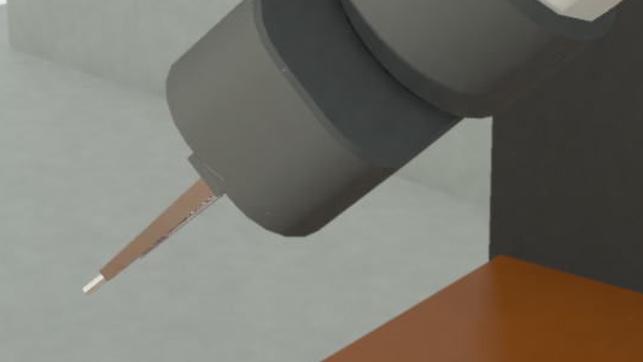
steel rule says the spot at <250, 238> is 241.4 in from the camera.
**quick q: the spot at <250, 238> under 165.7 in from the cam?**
No.

